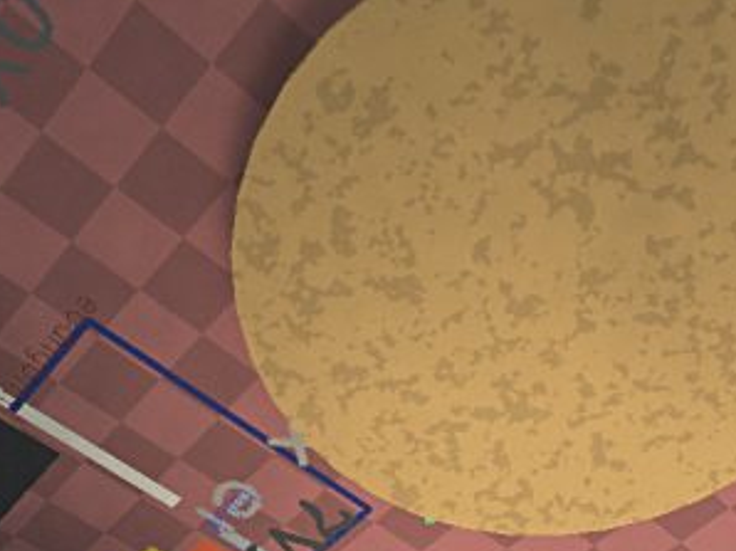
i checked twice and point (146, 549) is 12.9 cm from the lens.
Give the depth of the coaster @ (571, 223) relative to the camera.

approx. 9.9 cm

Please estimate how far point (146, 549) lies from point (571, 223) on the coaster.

approx. 8.1 cm

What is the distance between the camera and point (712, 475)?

approx. 11.5 cm

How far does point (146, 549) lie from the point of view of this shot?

12.9 cm

